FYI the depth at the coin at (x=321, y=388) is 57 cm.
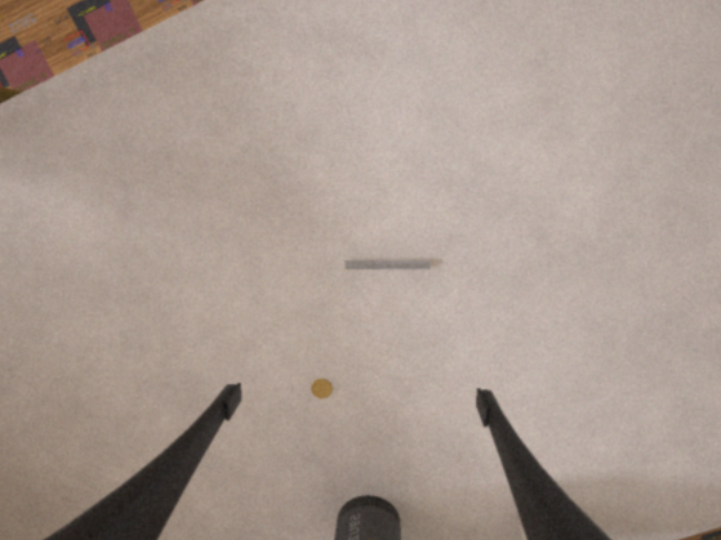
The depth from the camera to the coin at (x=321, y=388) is 57 cm.
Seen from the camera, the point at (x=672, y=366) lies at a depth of 54 cm.
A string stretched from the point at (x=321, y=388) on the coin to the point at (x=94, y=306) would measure 30 cm.
